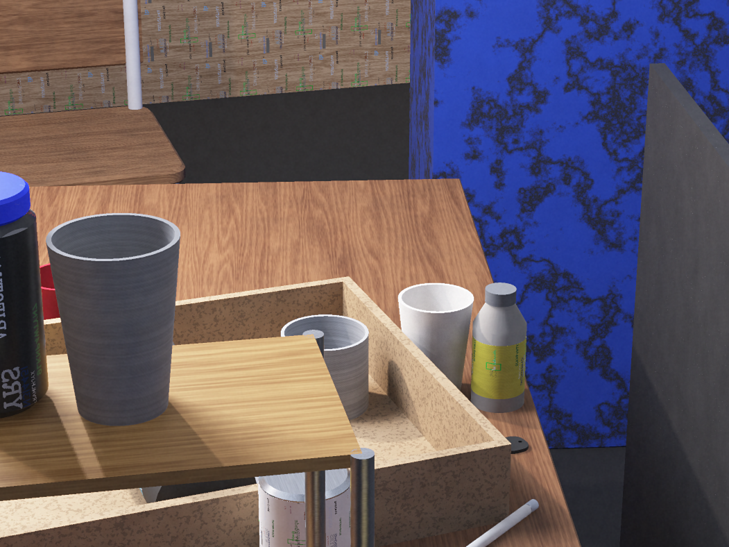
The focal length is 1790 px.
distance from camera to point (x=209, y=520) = 144.4 cm.
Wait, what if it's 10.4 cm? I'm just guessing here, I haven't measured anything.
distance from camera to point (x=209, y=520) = 144.4 cm.
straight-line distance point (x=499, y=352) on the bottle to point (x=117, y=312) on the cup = 77.6 cm.
